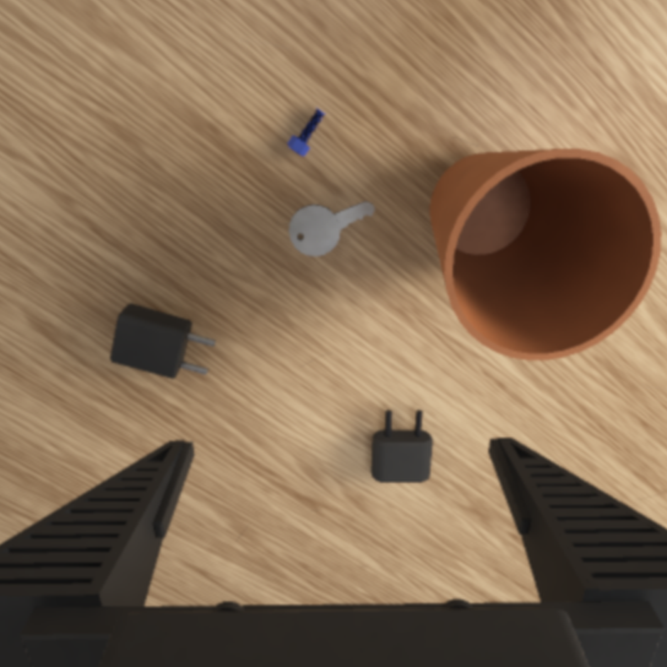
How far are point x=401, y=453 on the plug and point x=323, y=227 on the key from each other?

0.146 m.

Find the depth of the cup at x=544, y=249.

0.302 m.

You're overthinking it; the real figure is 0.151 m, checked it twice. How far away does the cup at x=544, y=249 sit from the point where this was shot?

0.151 m.

